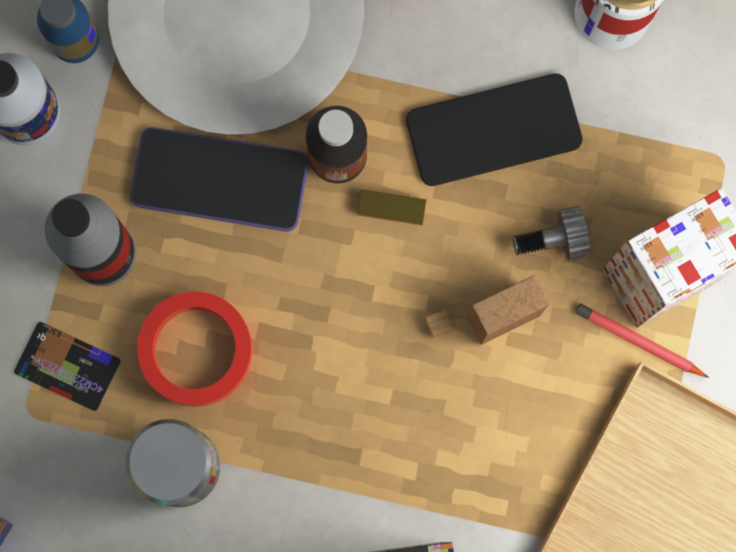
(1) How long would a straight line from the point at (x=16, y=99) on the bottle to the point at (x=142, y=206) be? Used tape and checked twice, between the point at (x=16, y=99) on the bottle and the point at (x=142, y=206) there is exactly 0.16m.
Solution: I get 0.16m.
